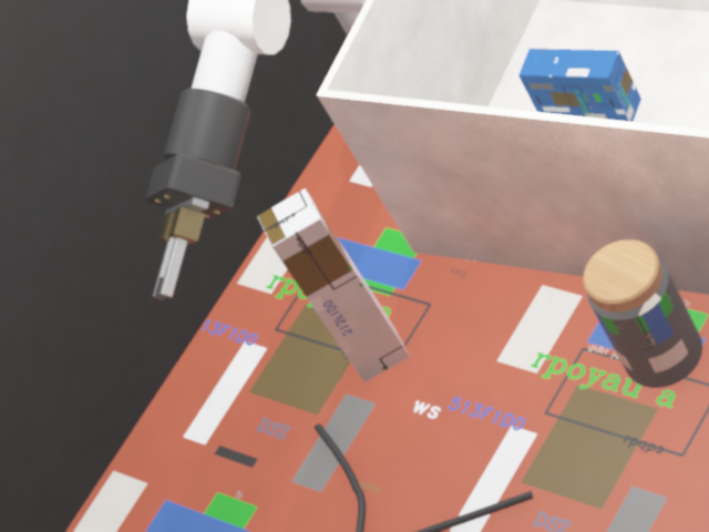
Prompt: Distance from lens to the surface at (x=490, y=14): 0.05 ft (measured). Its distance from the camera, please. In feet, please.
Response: It looks closer to 7.4 ft, so I'd double-check that 0.05 ft.

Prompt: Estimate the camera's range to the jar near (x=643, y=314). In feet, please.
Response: 6.3 ft

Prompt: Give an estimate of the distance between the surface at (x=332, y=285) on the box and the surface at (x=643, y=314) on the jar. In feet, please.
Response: 0.9 ft

